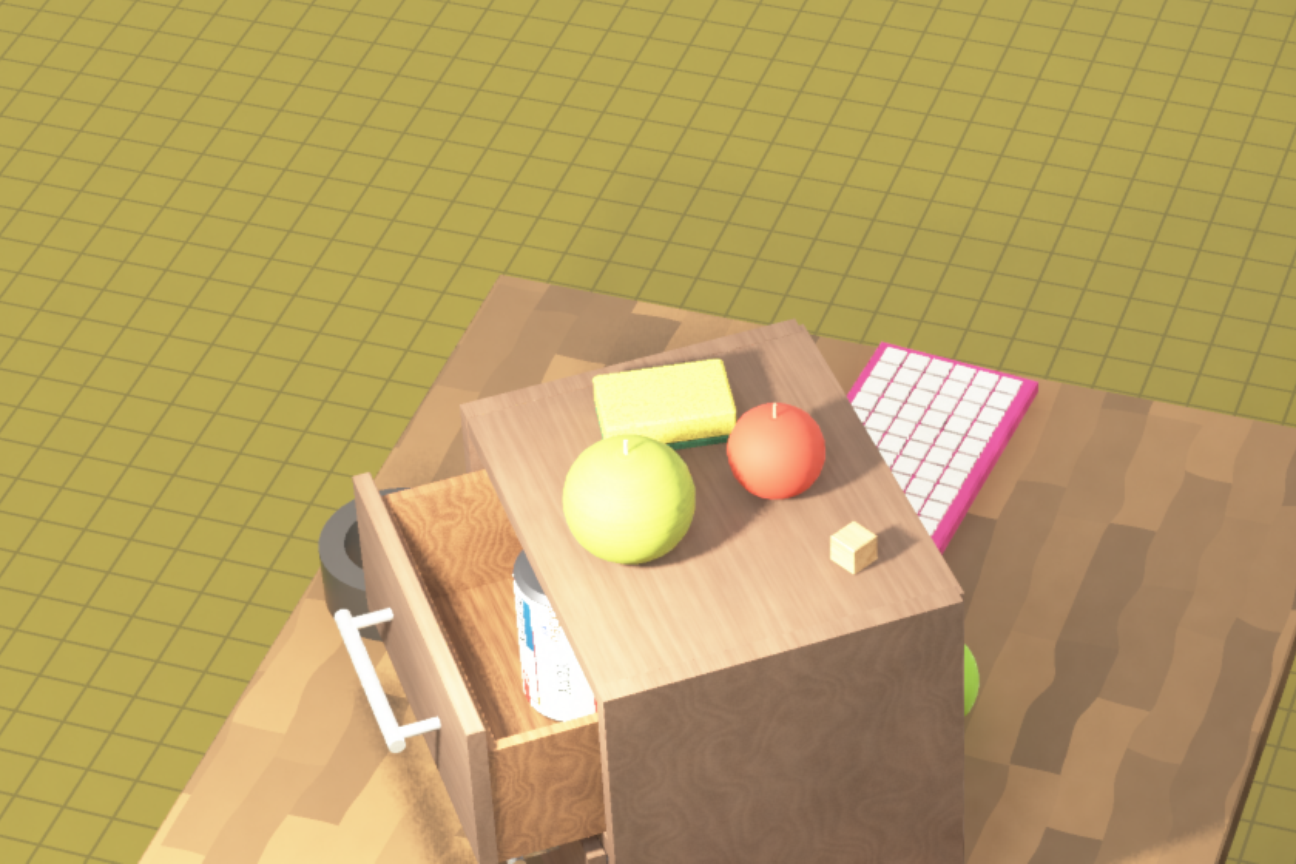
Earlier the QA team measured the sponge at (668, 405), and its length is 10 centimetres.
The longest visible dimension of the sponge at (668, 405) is 10 centimetres.
